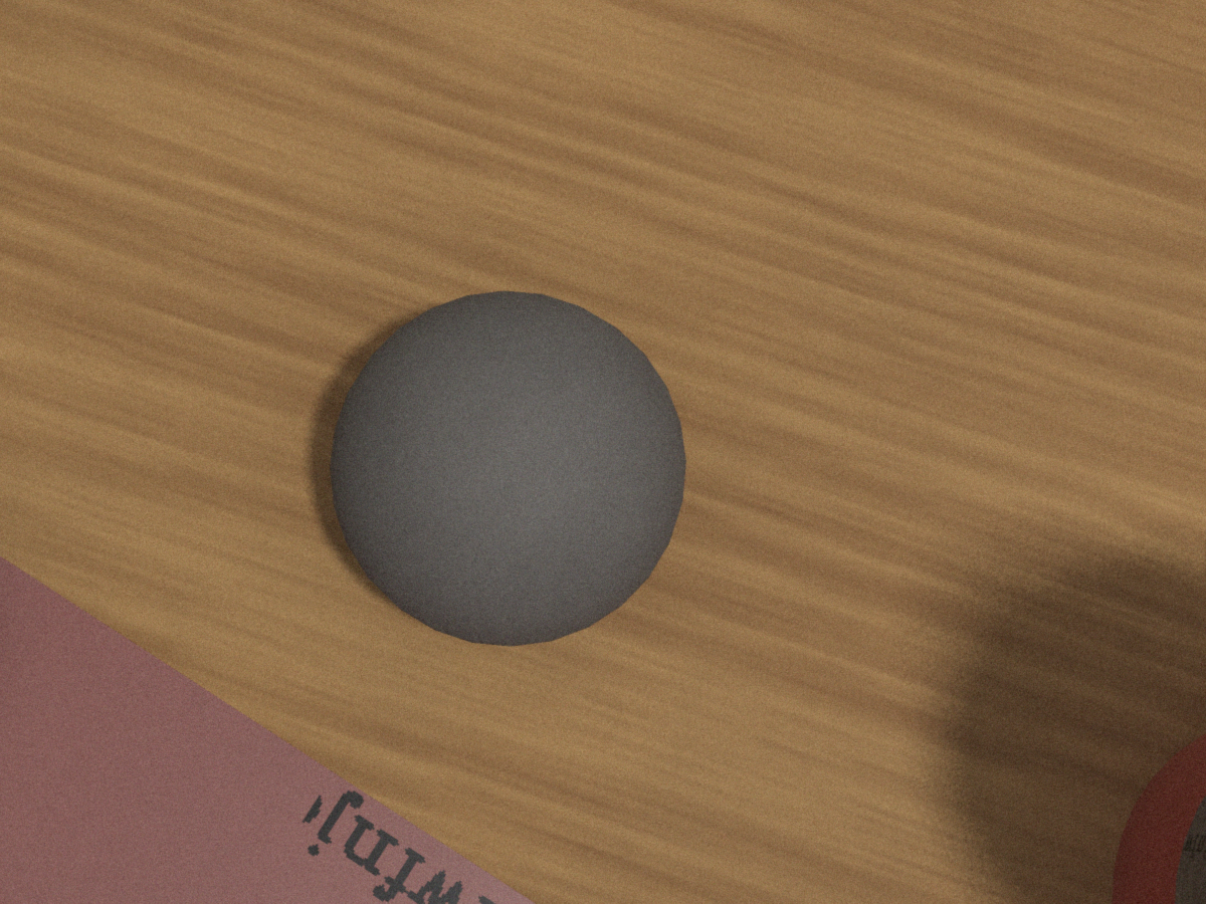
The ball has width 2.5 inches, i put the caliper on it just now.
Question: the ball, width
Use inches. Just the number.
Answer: 2.5

